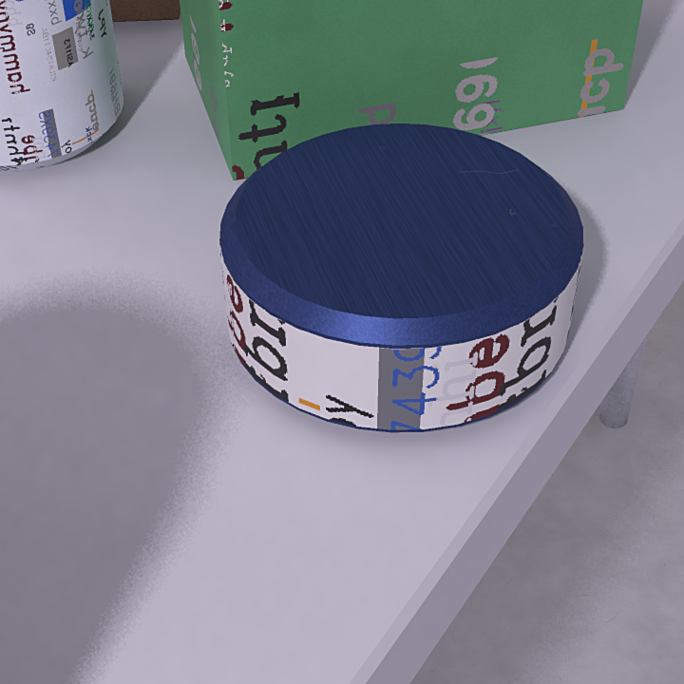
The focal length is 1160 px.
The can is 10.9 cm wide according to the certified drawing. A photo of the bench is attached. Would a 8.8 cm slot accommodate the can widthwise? no
